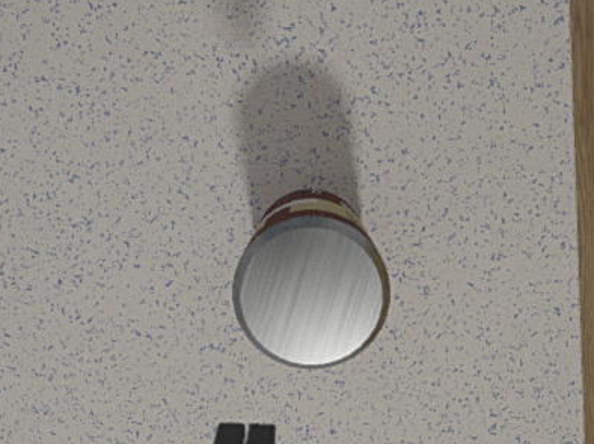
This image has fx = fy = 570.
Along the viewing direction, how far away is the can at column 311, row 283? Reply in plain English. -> The depth is 23.3 centimetres.
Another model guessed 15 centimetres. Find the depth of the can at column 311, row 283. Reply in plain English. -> I'd say 23.3 centimetres.
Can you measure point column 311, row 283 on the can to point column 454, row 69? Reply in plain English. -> Around 17.7 centimetres.
